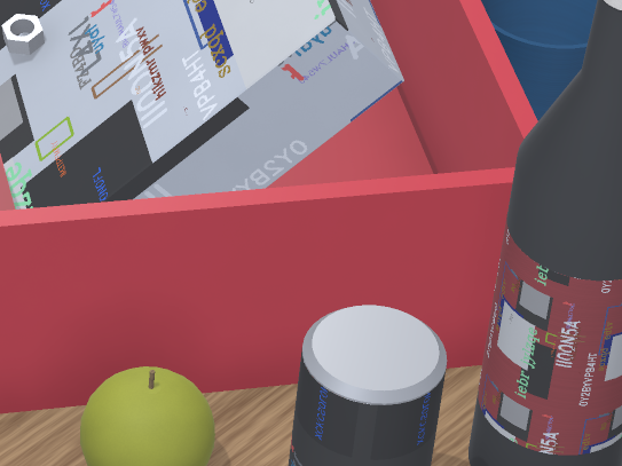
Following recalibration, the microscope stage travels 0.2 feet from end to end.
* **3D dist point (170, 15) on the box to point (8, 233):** 0.6 feet
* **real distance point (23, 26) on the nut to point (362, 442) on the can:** 1.2 feet
